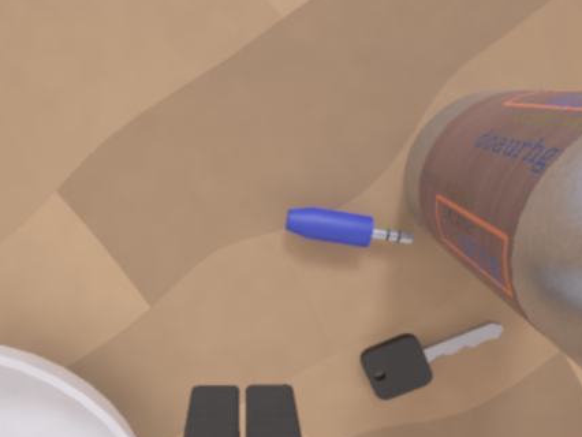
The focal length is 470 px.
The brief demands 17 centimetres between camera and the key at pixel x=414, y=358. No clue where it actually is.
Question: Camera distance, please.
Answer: 16.3 centimetres

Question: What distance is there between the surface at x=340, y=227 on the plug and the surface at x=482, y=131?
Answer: 4.8 centimetres

